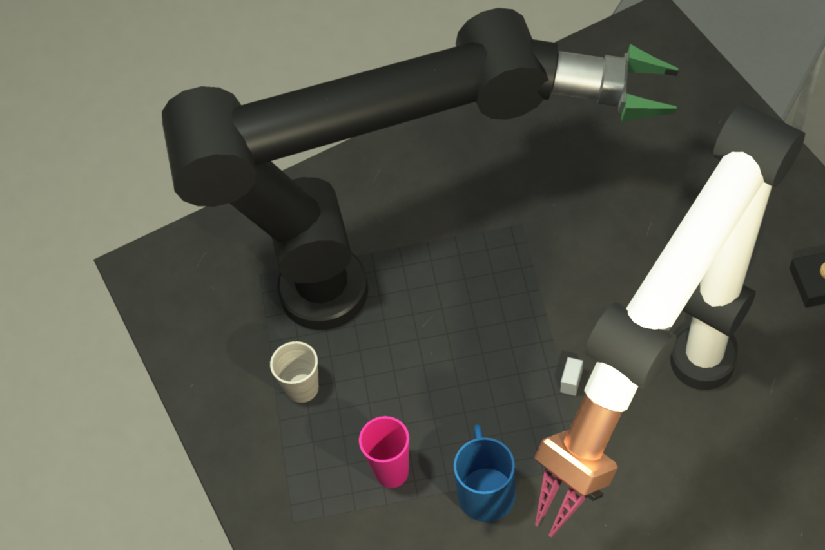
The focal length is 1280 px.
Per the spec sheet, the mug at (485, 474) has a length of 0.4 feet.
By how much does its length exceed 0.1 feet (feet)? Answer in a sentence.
That comes to 0.3 feet.
